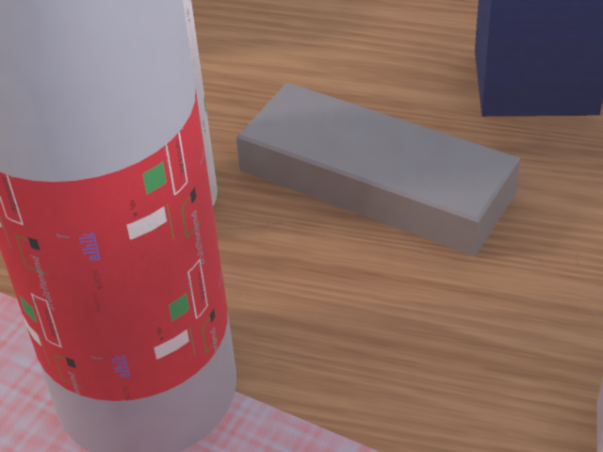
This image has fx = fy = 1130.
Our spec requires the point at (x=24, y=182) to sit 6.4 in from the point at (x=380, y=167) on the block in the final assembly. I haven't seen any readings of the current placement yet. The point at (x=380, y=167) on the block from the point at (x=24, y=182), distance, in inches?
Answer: 8.6
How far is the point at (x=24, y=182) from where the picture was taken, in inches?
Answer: 13.4
